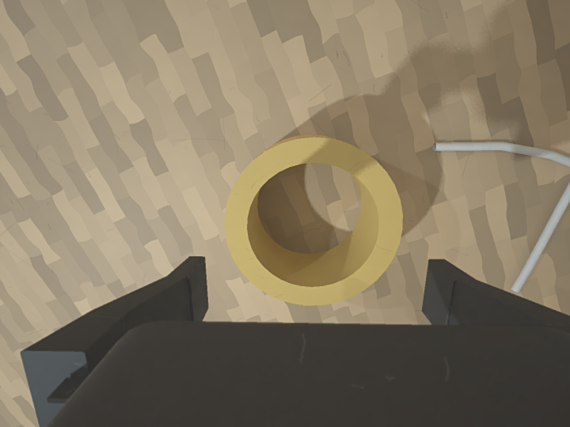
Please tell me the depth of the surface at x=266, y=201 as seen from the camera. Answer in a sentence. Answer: The surface at x=266, y=201 sits about 8.5 in away.
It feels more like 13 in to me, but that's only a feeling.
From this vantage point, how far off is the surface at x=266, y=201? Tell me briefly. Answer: 8.5 in or so.
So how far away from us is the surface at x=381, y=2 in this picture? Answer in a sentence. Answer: It's roughly 6.9 in from the lens.
